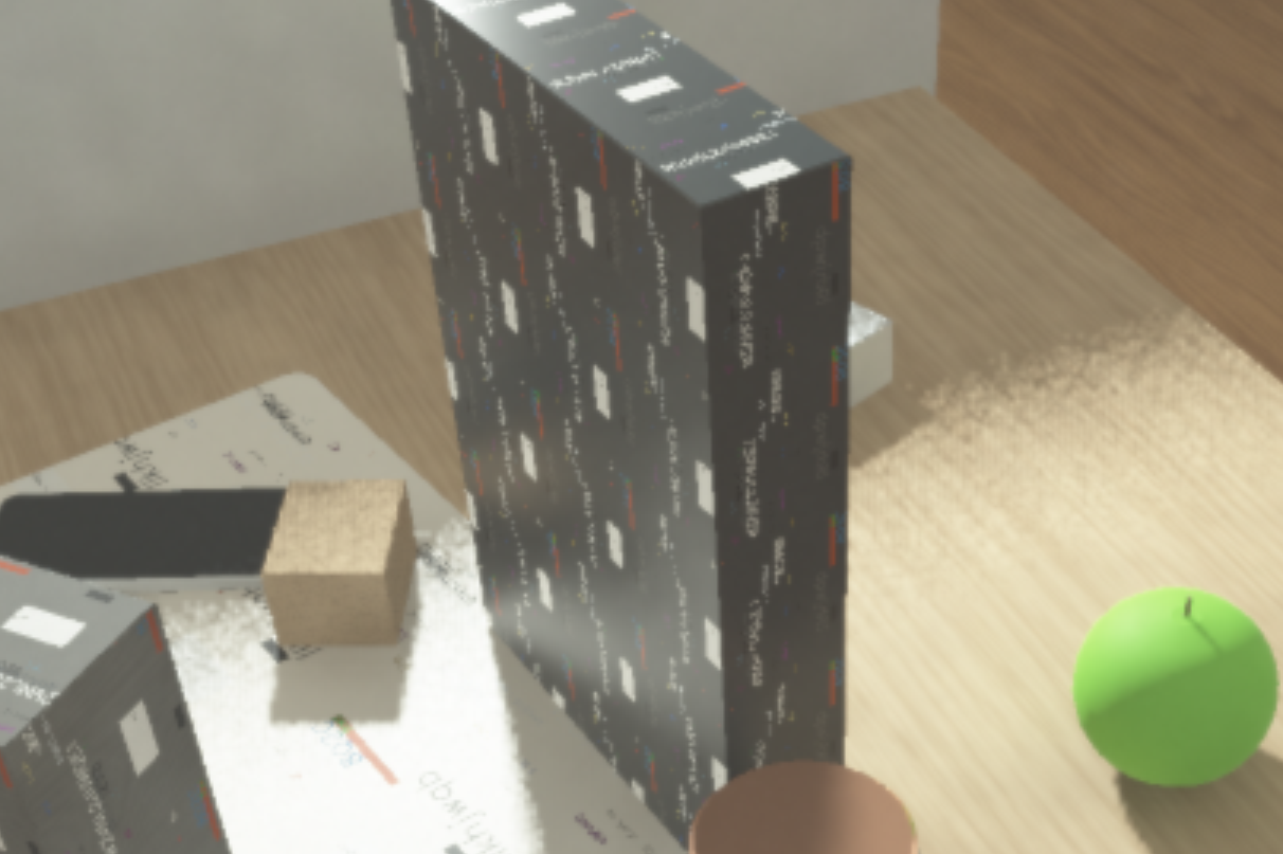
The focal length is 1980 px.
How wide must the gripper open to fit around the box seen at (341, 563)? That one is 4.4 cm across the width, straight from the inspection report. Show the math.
True span ≈ 4.4 cm (given)
There's nothing to calculate: the width is 4.4 cm.
